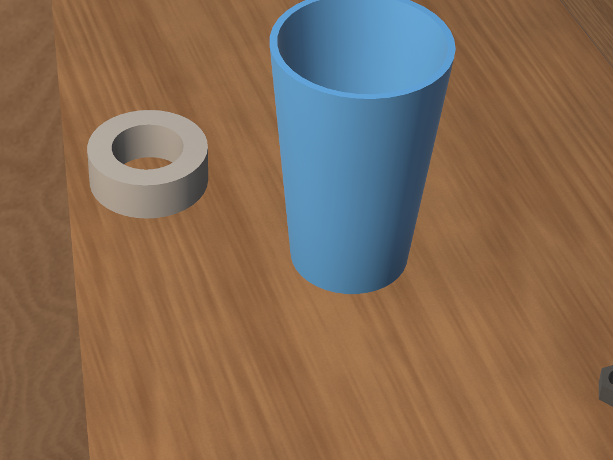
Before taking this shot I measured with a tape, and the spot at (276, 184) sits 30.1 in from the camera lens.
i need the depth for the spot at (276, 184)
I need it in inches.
It's 30.1 in, as stated.
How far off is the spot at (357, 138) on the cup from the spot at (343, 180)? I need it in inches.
I get 1 in.
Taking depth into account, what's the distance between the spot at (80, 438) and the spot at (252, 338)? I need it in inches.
It comes to 4.4 in.
